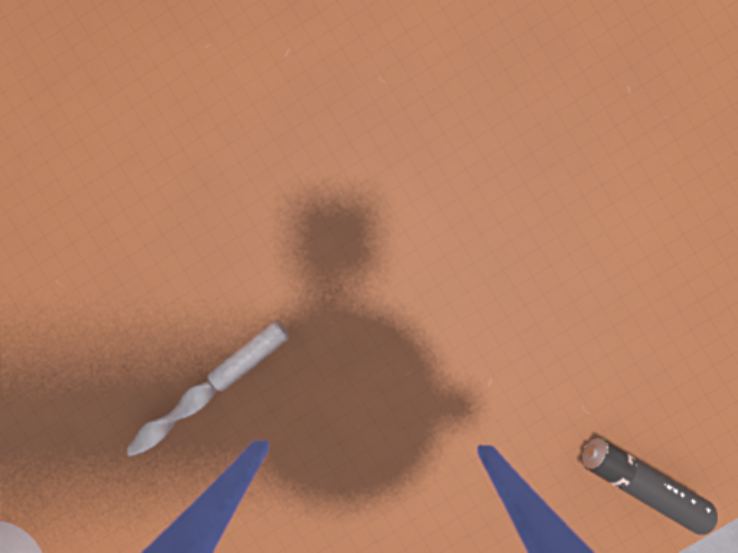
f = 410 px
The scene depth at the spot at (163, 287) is 17.7 cm.
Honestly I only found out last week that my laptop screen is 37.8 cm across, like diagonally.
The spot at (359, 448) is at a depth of 17.6 cm.
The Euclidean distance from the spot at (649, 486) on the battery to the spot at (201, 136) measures 22.9 cm.
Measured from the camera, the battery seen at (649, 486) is 15.9 cm away.
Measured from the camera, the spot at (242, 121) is 17.5 cm away.
